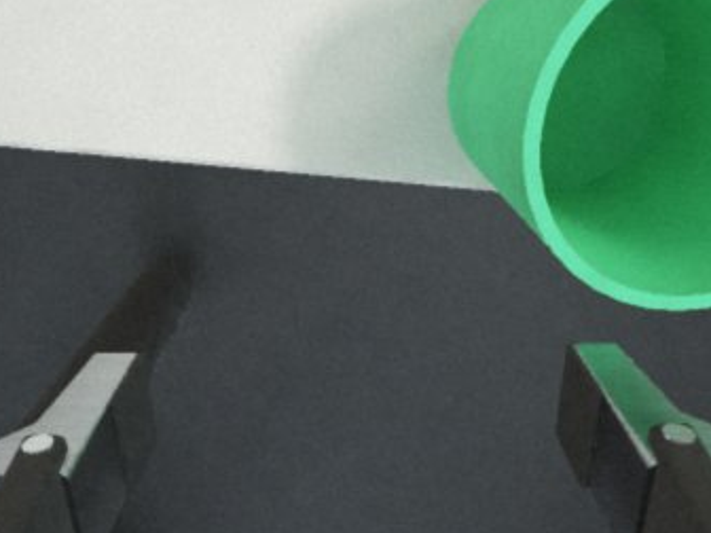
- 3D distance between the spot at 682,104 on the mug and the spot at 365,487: 108.3 cm
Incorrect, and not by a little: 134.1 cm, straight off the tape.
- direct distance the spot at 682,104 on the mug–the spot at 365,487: 134.1 cm
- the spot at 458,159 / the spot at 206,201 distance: 102.8 cm
